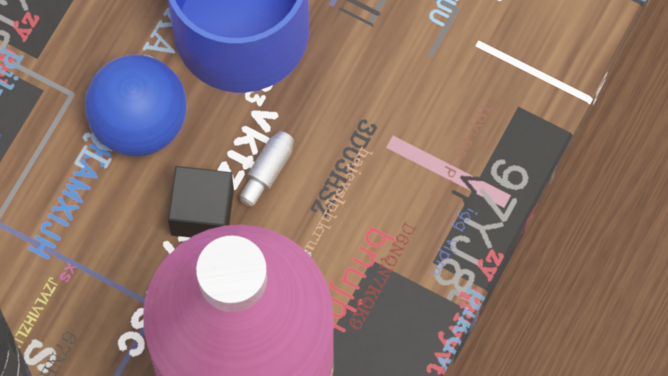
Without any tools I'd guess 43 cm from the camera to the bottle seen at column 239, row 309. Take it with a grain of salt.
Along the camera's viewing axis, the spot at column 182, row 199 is 143 cm out.
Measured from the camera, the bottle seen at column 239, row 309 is 114 cm away.
